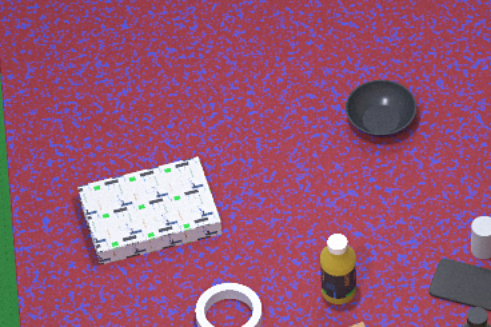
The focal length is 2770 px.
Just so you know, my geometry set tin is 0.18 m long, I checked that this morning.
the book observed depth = 4.36 m
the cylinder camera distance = 4.3 m
